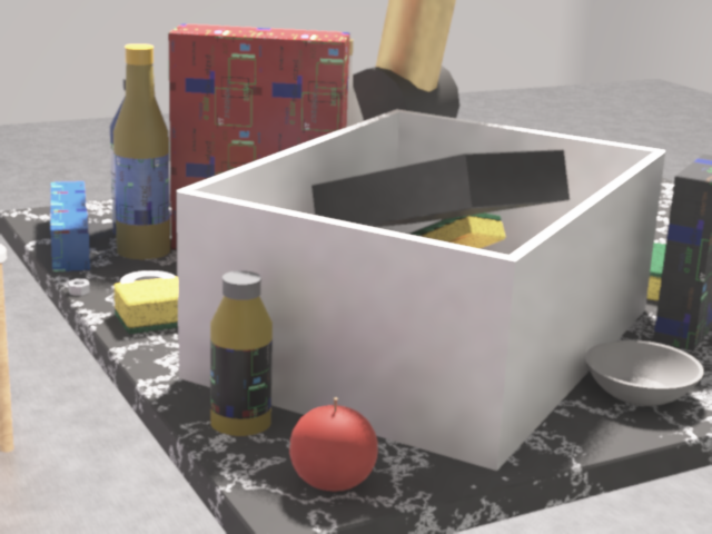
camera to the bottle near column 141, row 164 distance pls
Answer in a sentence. The scene depth at the bottle near column 141, row 164 is 1301 mm.
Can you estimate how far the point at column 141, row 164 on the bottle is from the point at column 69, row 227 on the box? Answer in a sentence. The direct distance between the point at column 69, row 227 on the box and the point at column 141, row 164 on the bottle works out to 103 mm.
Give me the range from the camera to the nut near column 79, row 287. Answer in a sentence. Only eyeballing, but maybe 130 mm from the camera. The range from the camera to the nut near column 79, row 287 is 1224 mm.
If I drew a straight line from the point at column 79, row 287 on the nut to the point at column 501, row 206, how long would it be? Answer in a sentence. In the real scene, the point at column 79, row 287 on the nut and the point at column 501, row 206 are separated by 459 mm, point to point.
